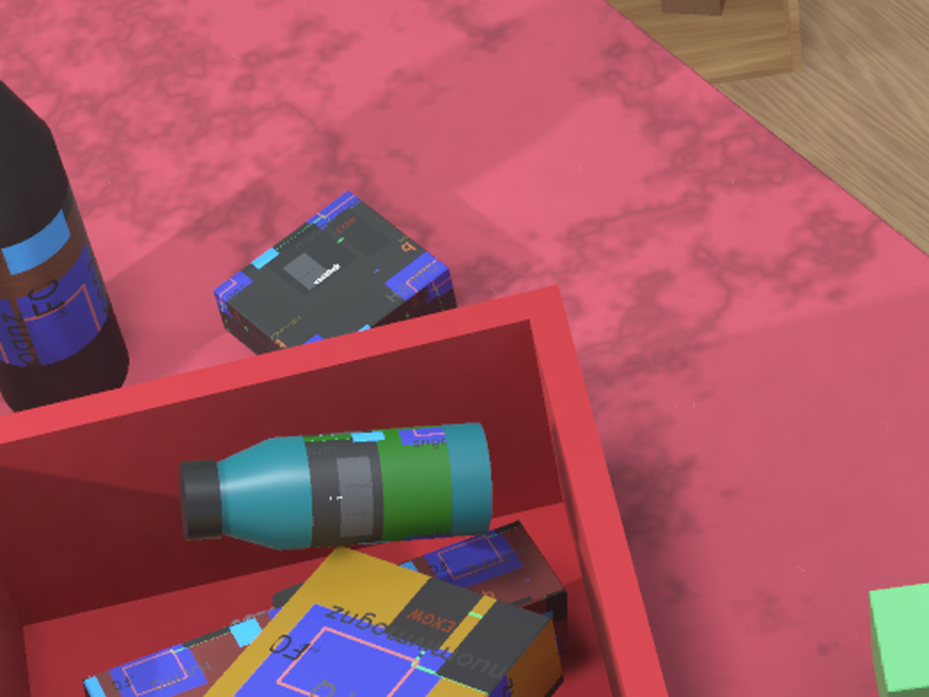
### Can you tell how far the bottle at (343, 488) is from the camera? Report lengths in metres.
roughly 1.147 meters

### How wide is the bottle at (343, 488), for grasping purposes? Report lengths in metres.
roughly 0.042 meters

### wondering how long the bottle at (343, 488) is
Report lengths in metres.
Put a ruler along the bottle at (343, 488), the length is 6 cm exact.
0.06 meters

